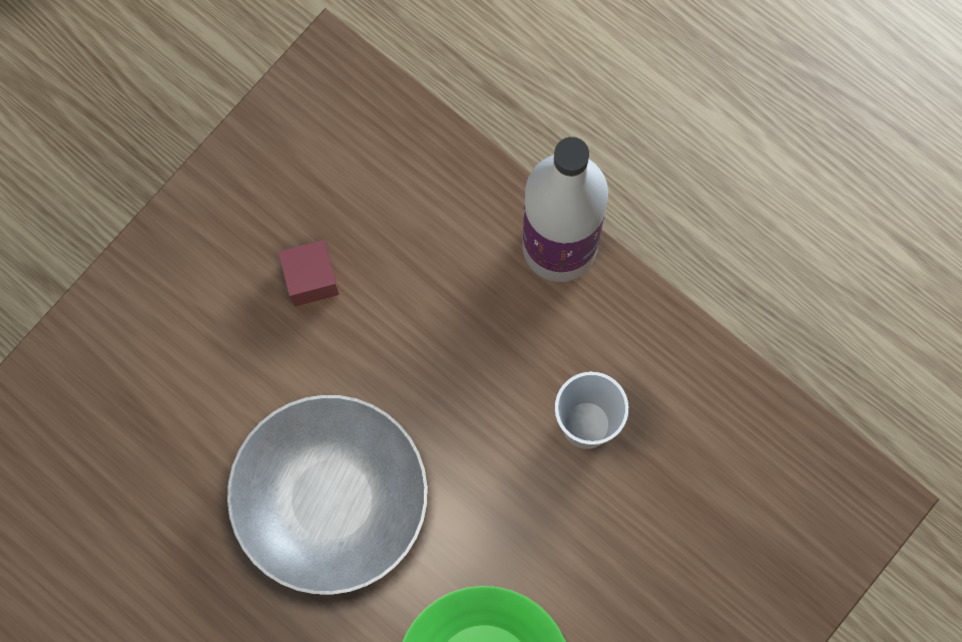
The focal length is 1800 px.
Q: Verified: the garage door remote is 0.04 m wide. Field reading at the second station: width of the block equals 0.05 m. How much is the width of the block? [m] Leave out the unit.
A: 0.05
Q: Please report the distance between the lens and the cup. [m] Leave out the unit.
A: 1.89
